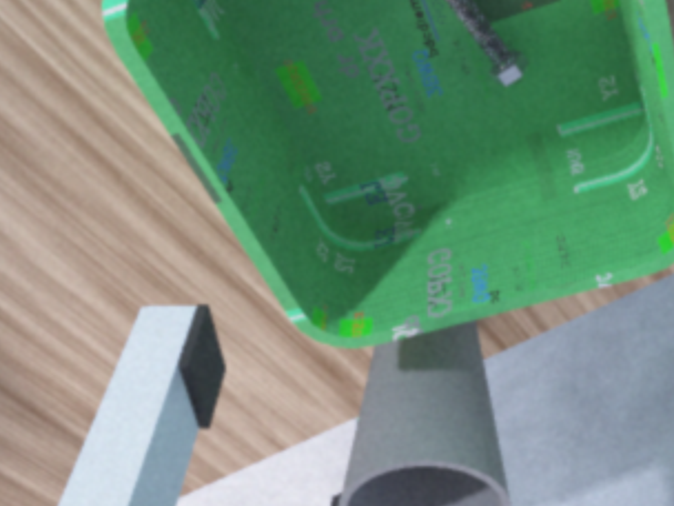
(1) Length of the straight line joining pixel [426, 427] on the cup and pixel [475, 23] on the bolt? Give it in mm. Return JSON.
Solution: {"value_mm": 147}
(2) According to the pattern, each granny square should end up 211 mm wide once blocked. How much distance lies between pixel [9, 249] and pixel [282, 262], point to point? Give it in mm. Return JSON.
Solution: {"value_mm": 155}
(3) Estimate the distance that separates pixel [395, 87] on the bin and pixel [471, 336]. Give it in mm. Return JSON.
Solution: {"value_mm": 118}
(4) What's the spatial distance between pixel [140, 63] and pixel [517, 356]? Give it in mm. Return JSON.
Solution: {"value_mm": 738}
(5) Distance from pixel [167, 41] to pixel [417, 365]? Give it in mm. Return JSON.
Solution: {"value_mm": 158}
